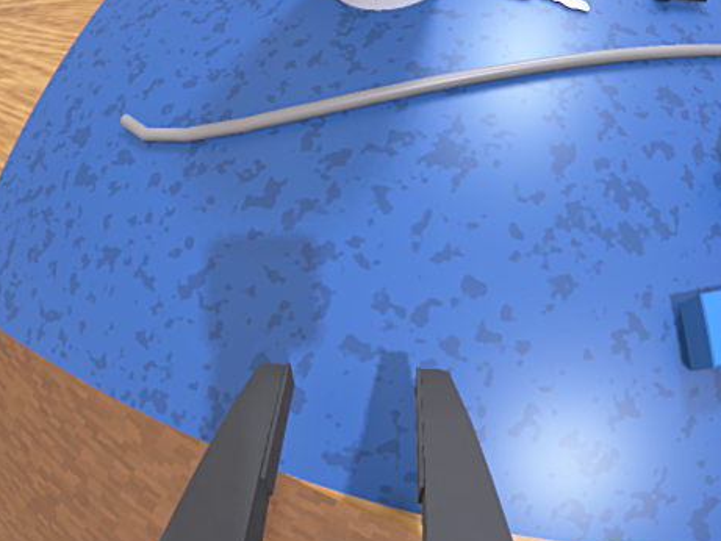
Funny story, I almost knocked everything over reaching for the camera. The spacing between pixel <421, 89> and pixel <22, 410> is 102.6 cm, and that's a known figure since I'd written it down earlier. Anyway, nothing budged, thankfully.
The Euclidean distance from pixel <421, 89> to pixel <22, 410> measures 102.6 cm.
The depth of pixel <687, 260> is 10.9 cm.
